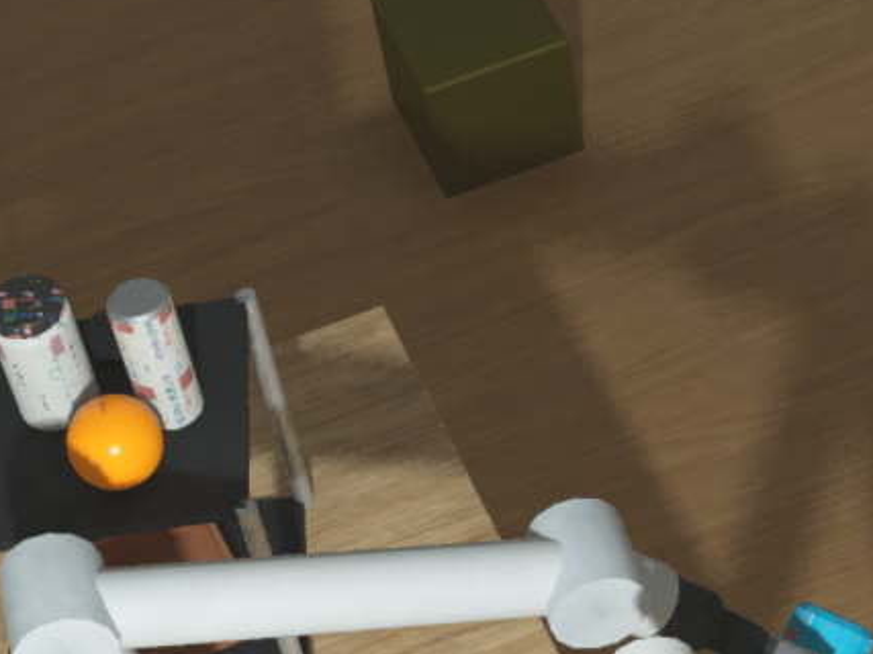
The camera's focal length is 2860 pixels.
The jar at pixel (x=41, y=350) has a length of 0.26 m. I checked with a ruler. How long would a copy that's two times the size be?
0.52 m.
